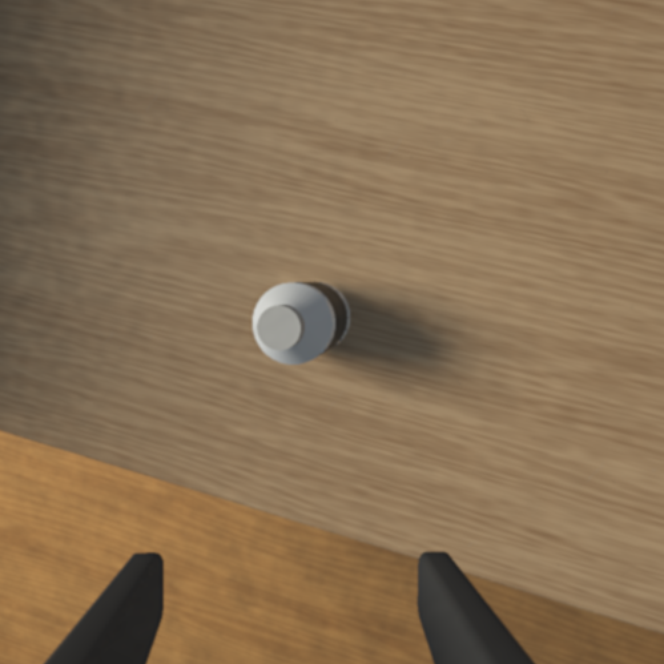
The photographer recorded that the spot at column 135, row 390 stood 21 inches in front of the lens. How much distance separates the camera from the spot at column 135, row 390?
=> 21 inches
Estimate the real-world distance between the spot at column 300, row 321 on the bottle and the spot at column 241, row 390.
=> about 5.8 inches
